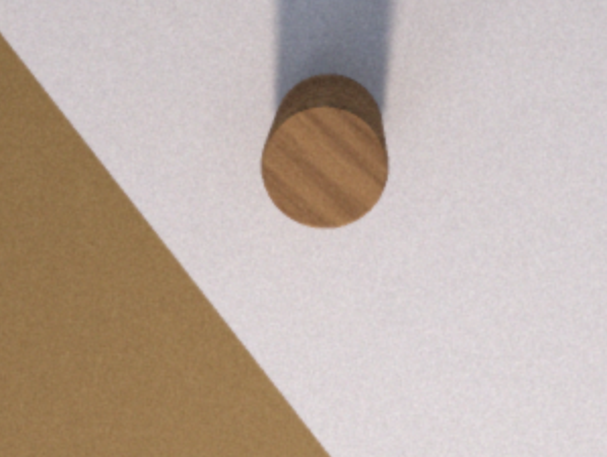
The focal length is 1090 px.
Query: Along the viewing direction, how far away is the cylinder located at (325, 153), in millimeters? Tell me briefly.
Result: 340 millimetres, roughly.
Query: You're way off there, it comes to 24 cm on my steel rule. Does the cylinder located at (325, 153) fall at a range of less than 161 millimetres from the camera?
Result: no
